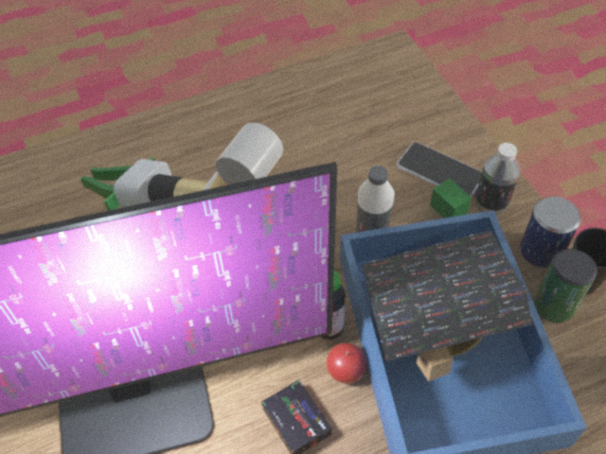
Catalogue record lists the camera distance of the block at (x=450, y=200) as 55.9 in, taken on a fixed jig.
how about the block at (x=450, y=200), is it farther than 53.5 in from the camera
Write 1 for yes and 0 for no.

1

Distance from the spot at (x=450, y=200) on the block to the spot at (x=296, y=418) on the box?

It comes to 20.6 in.

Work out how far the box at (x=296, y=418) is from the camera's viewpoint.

The depth is 46.9 in.

